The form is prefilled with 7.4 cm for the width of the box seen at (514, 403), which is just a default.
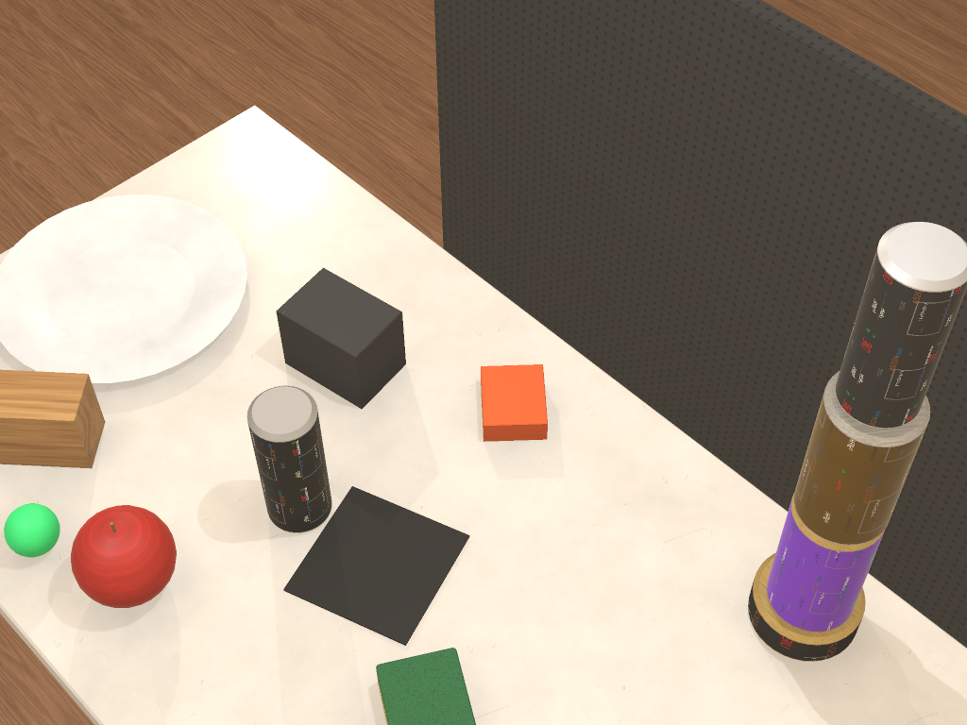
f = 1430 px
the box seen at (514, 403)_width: 5.5 cm.
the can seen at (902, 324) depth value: 80.1 cm.
